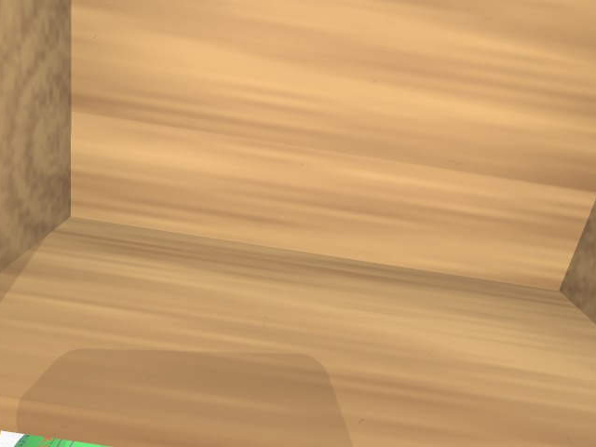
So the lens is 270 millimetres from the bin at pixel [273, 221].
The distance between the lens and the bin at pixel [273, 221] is 270 millimetres.
